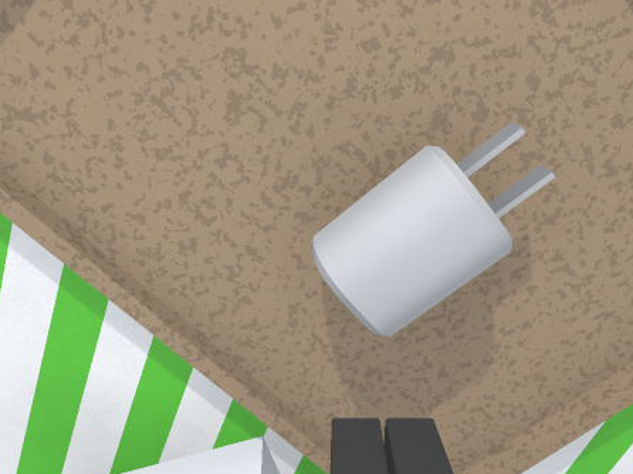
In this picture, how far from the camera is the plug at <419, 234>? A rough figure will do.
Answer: 12 cm
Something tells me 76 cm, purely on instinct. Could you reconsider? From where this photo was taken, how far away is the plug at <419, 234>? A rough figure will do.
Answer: 12 cm
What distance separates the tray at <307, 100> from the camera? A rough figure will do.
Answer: 13 cm
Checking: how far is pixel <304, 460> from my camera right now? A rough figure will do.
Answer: 18 cm
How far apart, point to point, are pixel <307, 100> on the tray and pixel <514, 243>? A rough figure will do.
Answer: 7 cm
